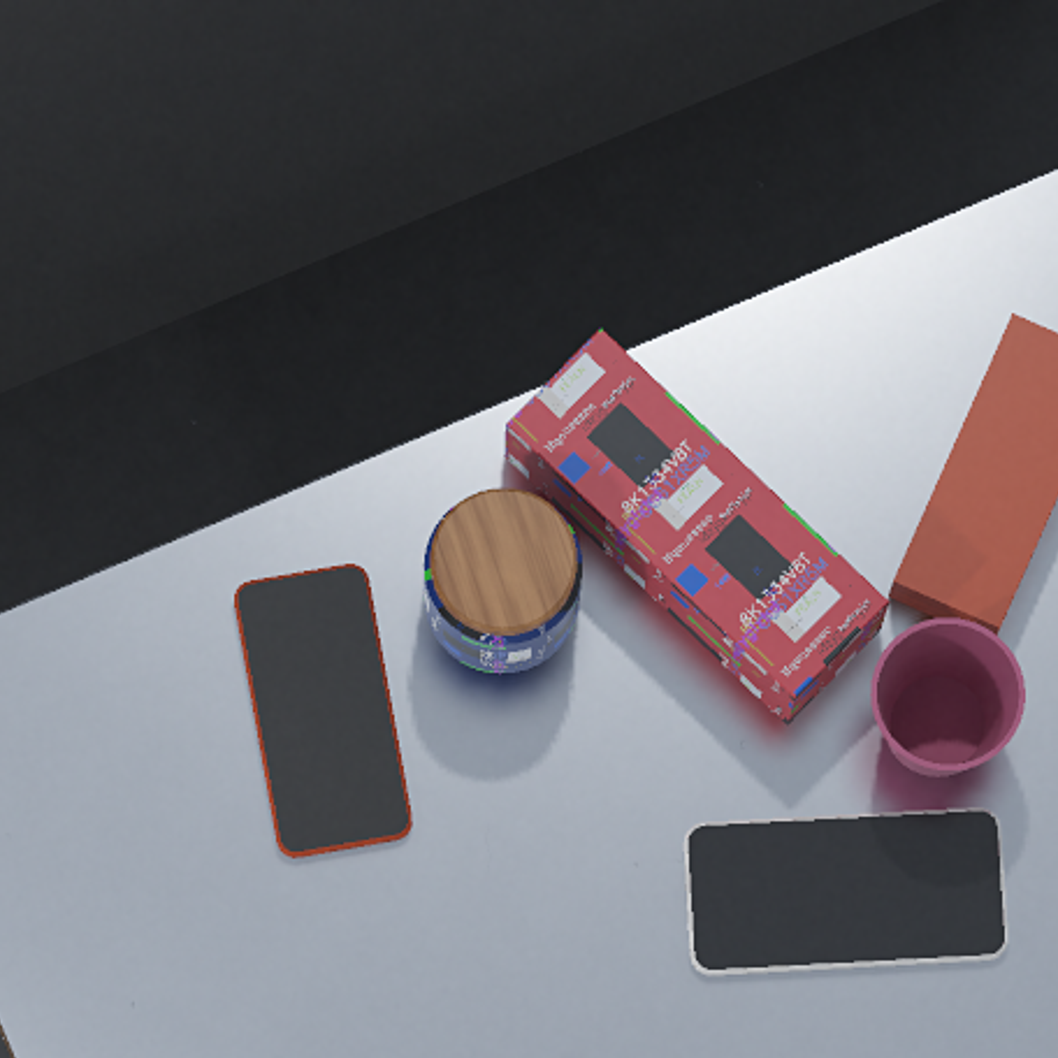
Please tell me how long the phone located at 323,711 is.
Around 14 cm

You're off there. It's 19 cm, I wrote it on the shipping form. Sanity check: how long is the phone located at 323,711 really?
19 cm

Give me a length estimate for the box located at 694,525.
Around 27 cm

